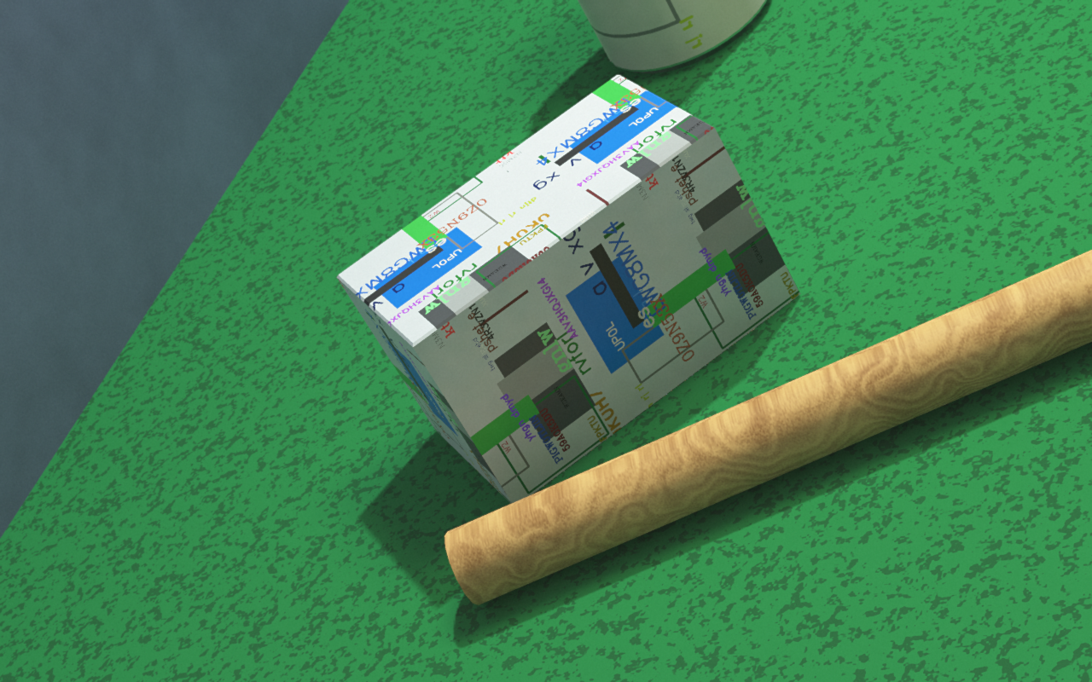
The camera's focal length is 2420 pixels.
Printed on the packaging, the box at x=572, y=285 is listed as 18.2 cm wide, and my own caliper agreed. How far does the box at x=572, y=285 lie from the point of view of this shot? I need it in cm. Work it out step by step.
Physical size ≈ 18.2 cm (given)
Edges: (415, 399), (735, 169)
Size in the image = √((735 − 415)² + (399 − 169)²) = 394 px
Distance = focal length × physical size / size in the image = 2420 × 18.2 / 394 = 111.8 cm
